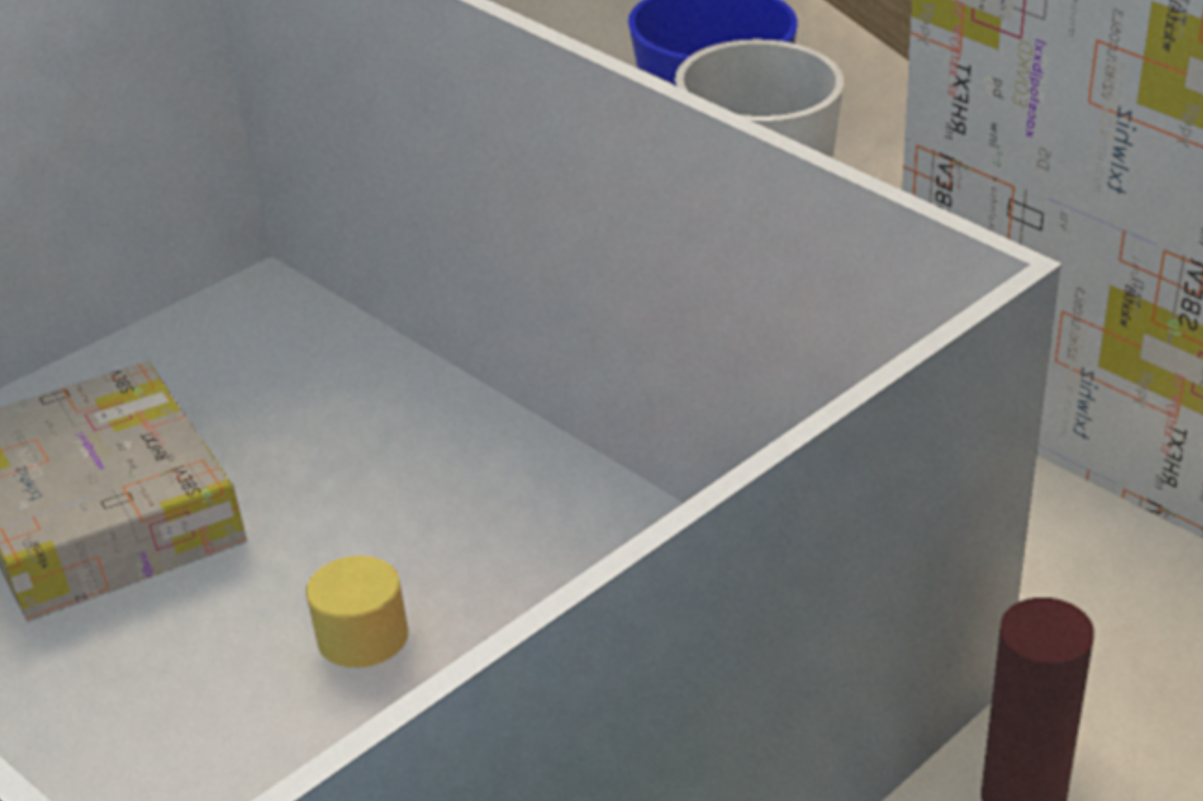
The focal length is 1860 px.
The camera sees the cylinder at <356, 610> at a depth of 0.612 m.
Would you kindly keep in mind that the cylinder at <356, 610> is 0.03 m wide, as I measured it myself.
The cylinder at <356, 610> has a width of 0.03 m.
